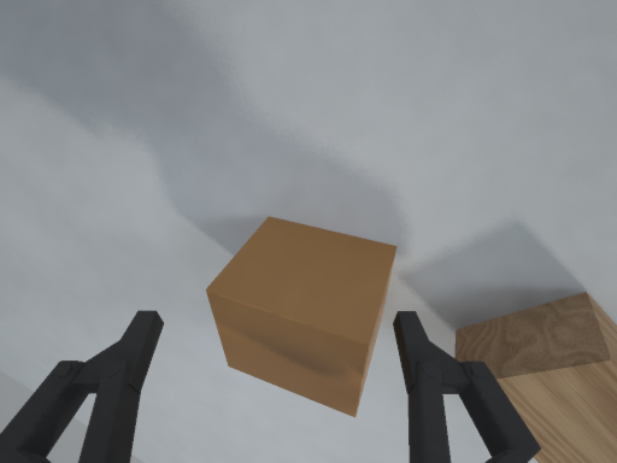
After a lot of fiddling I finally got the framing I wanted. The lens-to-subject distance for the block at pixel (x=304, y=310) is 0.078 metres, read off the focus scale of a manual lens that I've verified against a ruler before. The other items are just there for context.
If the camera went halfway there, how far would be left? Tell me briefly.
That comes to 0.039 metres.
